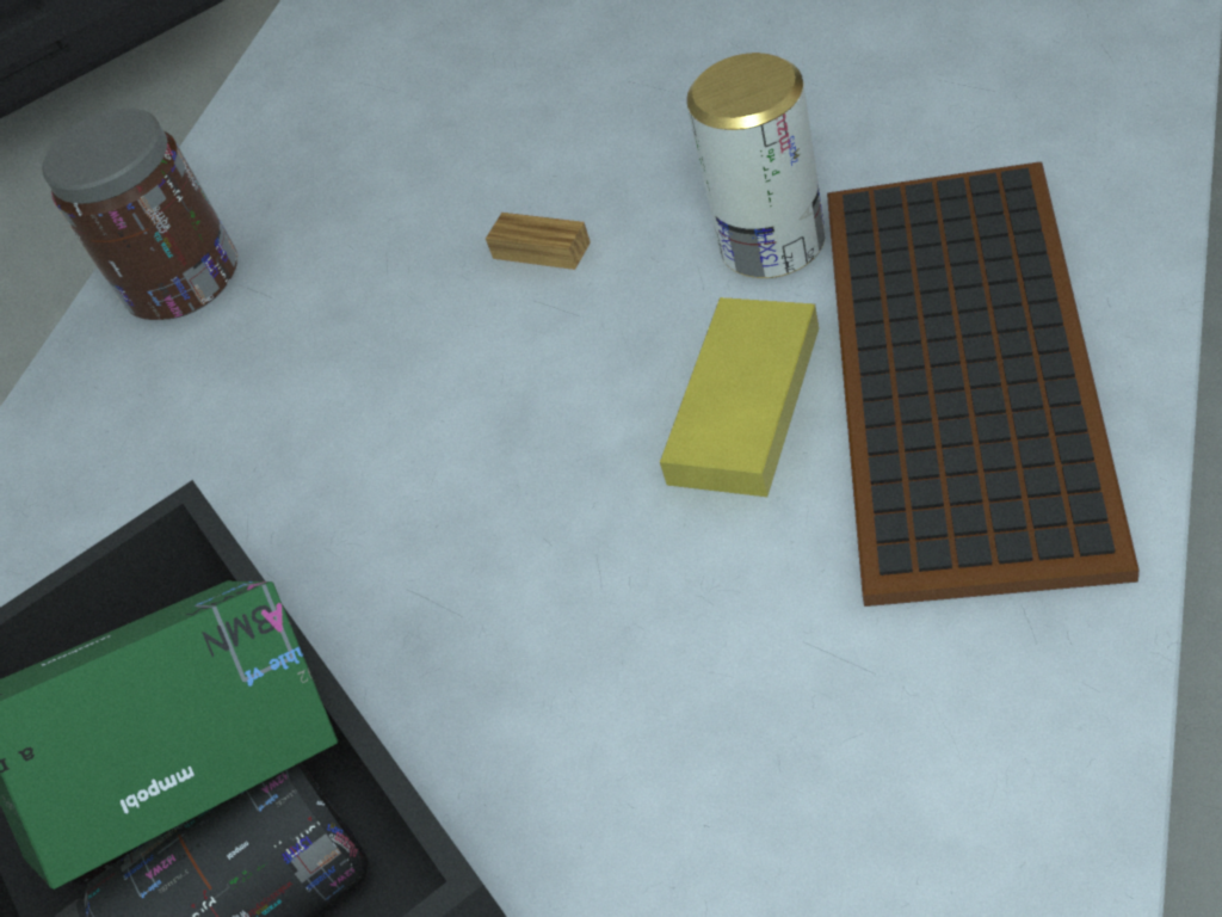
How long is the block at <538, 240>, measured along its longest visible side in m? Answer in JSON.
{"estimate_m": 0.065}
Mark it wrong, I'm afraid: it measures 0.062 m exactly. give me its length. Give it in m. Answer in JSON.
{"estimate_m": 0.062}
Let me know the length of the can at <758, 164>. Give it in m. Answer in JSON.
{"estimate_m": 0.125}
